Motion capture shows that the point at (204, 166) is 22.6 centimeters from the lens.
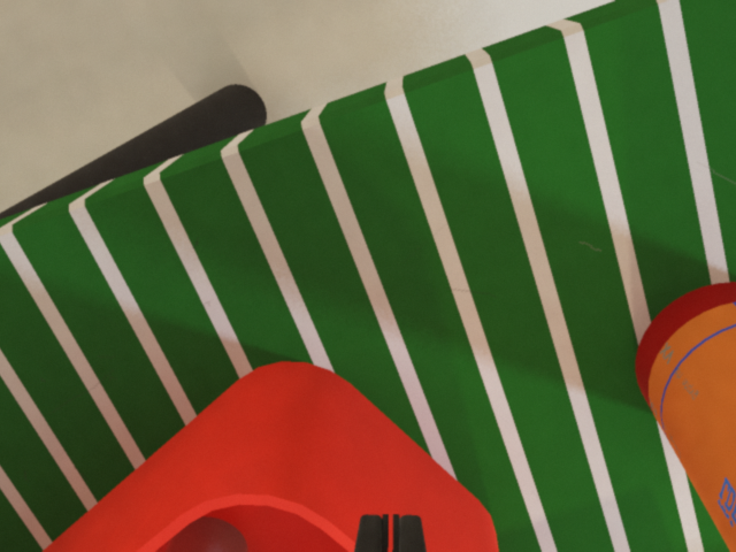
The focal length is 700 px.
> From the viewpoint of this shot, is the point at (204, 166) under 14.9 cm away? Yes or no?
No.
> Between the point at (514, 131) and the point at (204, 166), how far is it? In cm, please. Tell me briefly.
I get 9.9 cm.
